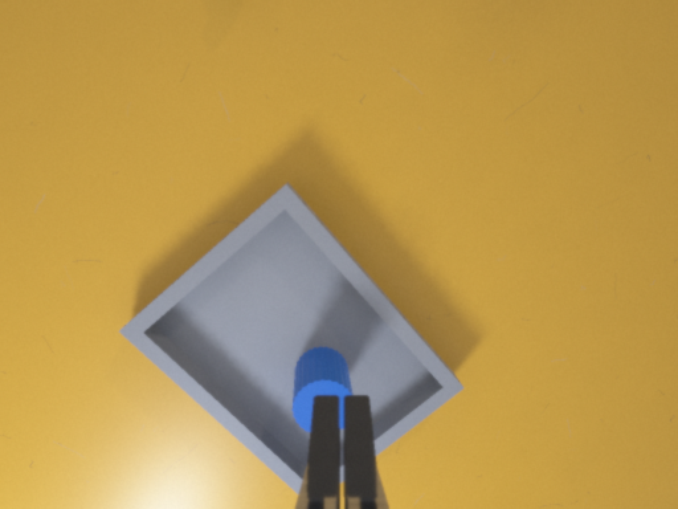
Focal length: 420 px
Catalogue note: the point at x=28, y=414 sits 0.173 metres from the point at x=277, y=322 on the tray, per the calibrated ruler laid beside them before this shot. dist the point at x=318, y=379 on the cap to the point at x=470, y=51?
0.204 metres
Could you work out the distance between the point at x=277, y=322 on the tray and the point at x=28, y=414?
0.173 metres
